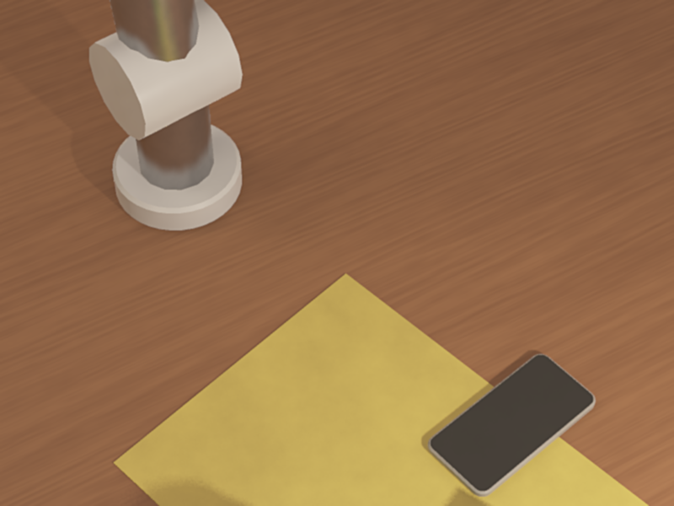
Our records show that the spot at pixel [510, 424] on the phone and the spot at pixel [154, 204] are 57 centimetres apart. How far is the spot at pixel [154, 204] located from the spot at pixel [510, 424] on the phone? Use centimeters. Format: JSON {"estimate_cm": 57}
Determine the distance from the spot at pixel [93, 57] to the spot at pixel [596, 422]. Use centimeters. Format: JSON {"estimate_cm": 79}
